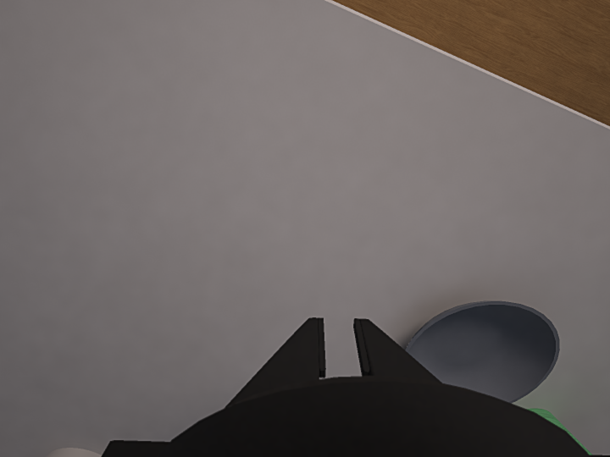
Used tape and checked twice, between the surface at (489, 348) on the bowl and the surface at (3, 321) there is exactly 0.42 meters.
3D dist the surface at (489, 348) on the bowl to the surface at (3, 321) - 0.42 meters.
